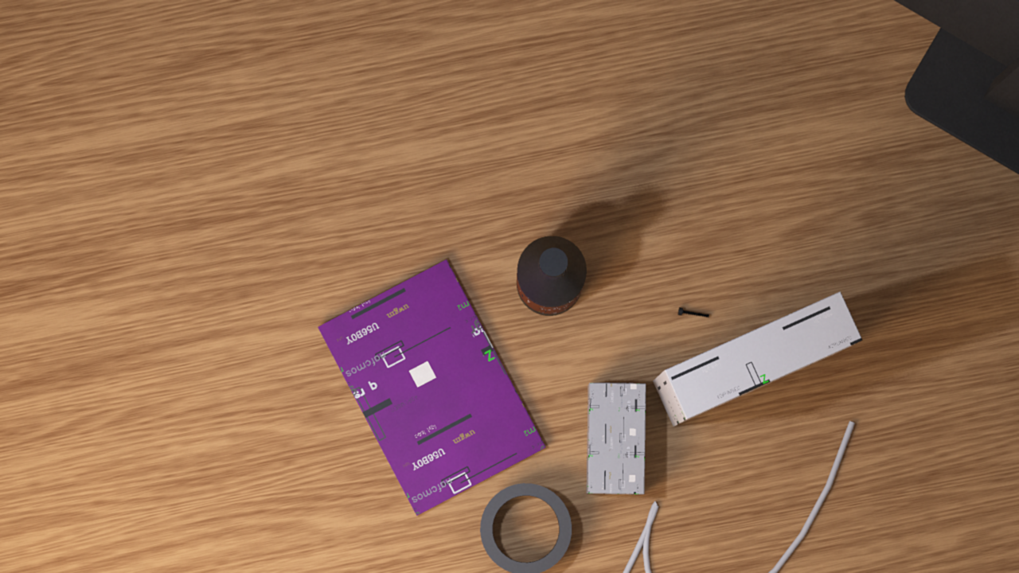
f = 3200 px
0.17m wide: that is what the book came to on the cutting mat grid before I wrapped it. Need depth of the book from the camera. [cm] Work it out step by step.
Physical size: about 17.0 cm (your figure)
Edge pixels: (367, 421), (495, 353)
Apparent size = sqrt((495 - 367)^2 + (421 - 353)^2) = 145 px
Depth = focal length * physical size / apparent size = 3200 * 17.0 / 145 = 375.2 cm
